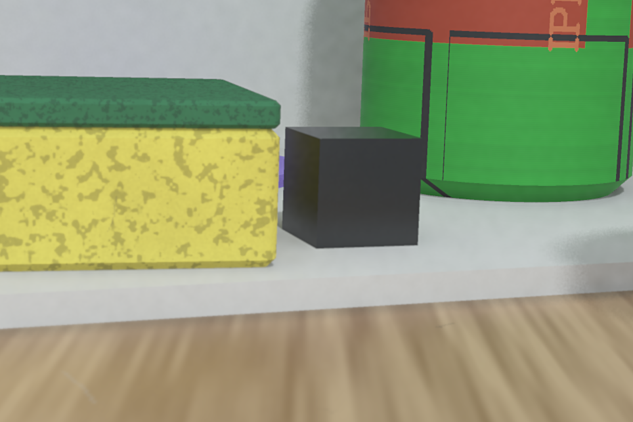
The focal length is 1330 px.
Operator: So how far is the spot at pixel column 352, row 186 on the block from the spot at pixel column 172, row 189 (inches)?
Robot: 2
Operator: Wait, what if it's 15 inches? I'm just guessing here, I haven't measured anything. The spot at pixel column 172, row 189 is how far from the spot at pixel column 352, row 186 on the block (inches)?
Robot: 2
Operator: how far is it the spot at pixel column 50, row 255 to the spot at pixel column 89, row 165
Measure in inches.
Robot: 0.8
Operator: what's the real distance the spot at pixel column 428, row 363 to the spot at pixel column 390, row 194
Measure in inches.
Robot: 3.2
